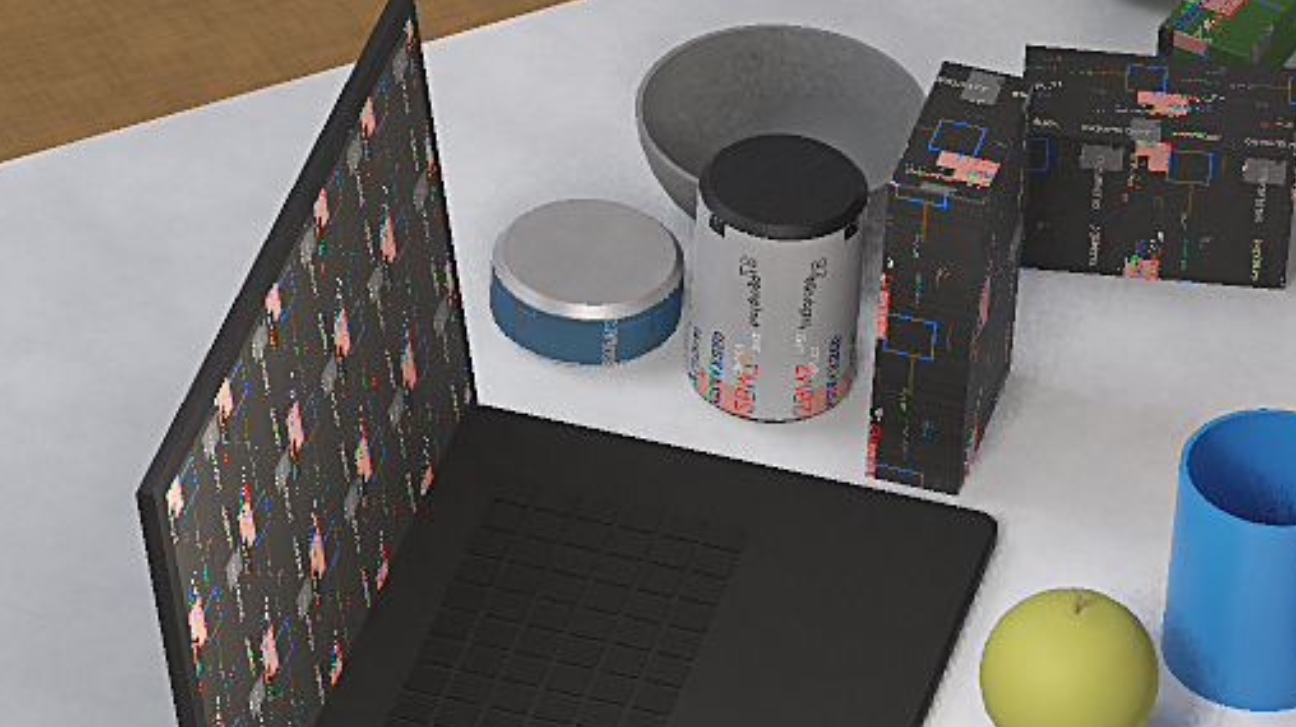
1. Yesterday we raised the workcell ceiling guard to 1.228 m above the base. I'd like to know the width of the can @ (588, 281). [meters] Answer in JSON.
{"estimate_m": 0.08}
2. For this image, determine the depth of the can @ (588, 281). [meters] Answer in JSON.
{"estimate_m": 4.68}
